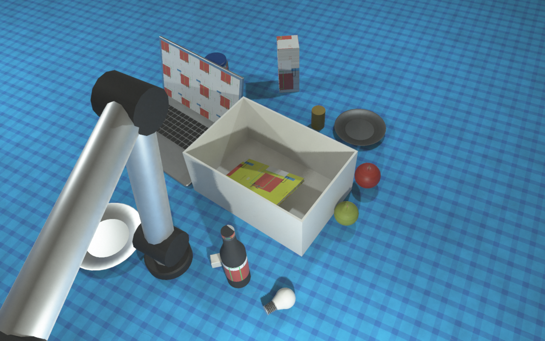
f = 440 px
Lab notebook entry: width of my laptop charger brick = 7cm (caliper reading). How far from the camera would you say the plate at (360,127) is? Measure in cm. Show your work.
True size ≈ 16.1 cm
Edges: (334, 127), (385, 127)
Apparent size = 385 − 334 = 51 px
Distance from the camera = focal length × true size ÷ apparent size = 440 × 16.1 ÷ 51 = 138.9 cm
